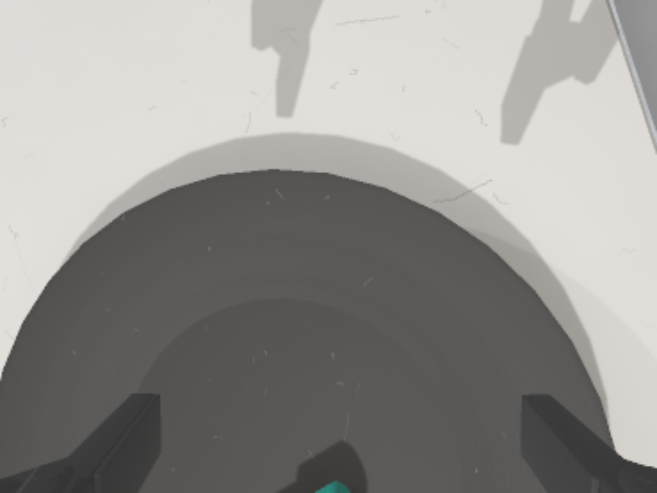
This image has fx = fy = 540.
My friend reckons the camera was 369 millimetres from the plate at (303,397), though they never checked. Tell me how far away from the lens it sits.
245 millimetres.

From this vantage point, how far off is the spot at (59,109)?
255 millimetres.

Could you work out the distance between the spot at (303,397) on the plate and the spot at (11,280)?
156 millimetres.

